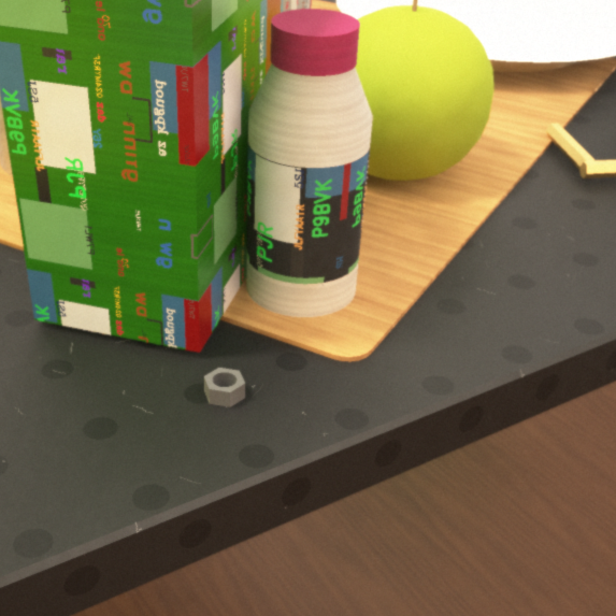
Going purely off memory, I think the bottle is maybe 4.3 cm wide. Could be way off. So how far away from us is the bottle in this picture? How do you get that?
Actual size ≈ 4.3 cm
Opposite edges: (247, 161), (368, 164)
Size in pixels = √((368 - 247)² + (164 - 161)²) = 121 px
Focal length ≈ 950 px
Distance = focal length · actual size / size in pixels = 950 · 4.3 / 121 = 33.8 cm
